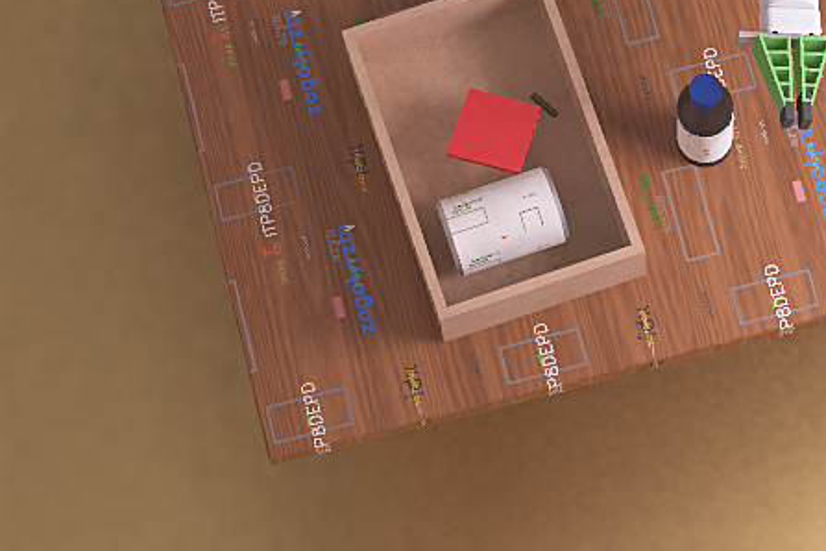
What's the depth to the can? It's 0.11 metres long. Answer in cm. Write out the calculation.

Real span = 11.0 cm (from the question)
Edge pixels: (447, 239), (559, 202)
Span in pixels = √((559 - 447)² + (239 - 202)²) = 118 px
Focal length ≈ 3920 px
Distance = focal length · real span / span in pixels = 3920 · 11.0 / 118 = 365.4 cm
